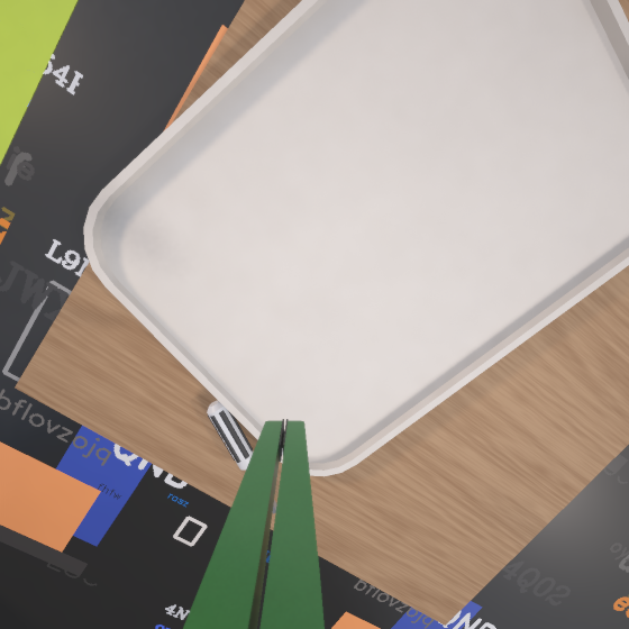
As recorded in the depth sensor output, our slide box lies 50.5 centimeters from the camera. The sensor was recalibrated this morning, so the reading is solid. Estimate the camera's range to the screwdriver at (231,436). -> 20.9 centimeters.
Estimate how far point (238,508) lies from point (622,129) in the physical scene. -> 27.1 centimeters.
